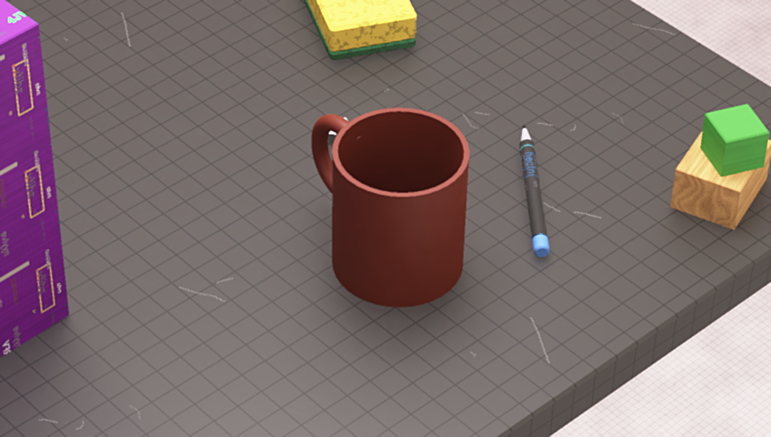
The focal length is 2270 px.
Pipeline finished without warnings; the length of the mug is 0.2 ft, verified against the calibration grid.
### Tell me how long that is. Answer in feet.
0.2

